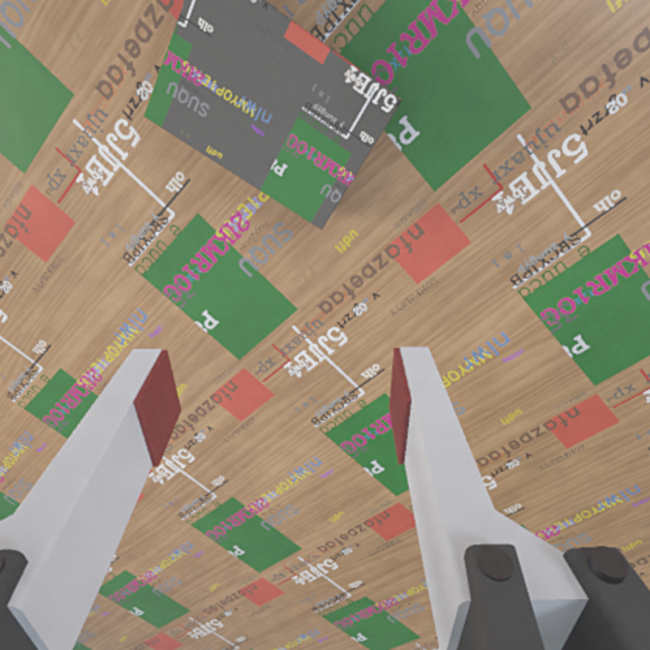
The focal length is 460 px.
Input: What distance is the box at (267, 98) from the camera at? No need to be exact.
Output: Roughly 30 centimeters.
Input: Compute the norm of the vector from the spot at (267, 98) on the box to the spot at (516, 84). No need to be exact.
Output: Roughly 17 centimeters.
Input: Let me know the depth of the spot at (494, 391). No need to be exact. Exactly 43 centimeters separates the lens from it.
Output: 43 centimeters.
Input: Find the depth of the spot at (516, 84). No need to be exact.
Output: Roughly 31 centimeters.
